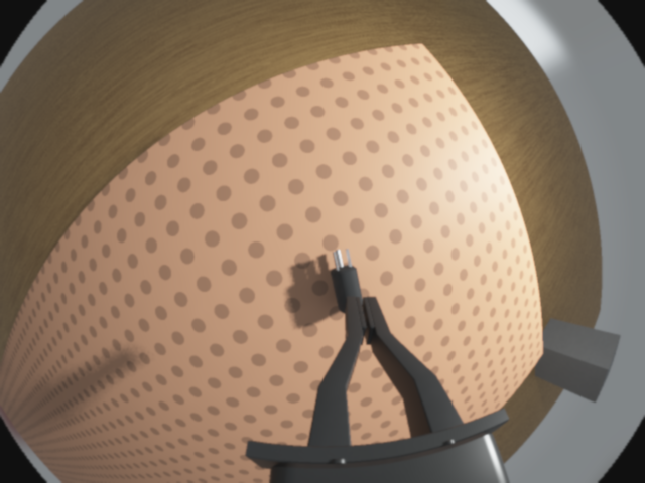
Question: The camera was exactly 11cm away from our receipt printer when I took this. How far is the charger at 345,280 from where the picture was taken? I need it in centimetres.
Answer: 20.1

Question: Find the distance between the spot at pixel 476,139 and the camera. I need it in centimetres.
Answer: 26.9

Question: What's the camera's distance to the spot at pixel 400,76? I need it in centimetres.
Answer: 24.7

